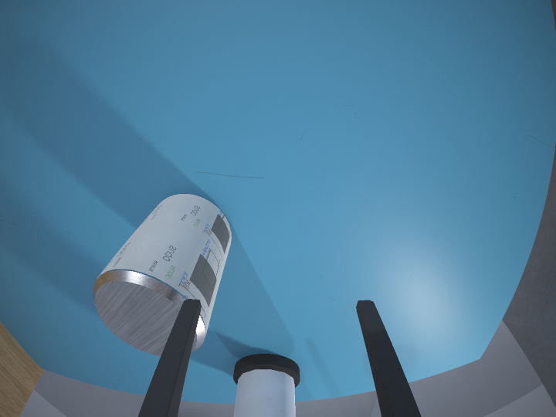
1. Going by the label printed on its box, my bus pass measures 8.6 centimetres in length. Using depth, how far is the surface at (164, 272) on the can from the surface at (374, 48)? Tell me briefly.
About 20.1 centimetres.
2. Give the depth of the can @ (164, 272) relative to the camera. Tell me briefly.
The depth is 13.1 centimetres.
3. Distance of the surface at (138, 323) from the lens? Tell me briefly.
13.5 centimetres.
